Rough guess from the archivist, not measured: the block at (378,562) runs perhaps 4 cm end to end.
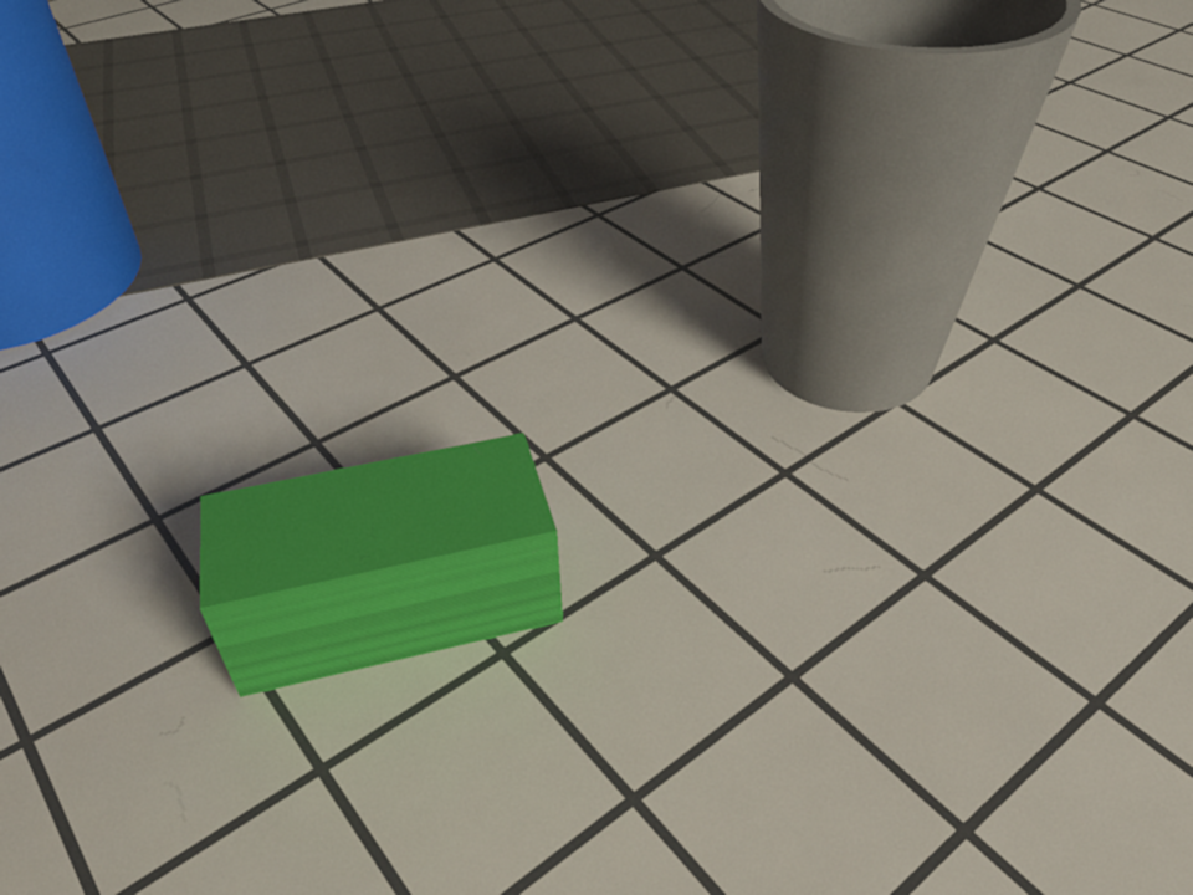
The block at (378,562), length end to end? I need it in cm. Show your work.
Distance ≈ 20.9 cm
Endpoints: (200, 601), (552, 519)
Apparent size = √((552 − 200)² + (601 − 519)²) = 361 px
Focal length ≈ 1020 px
Real size = distance × apparent size / focal length = 20.9 × 361 / 1020 = 7.4 cm
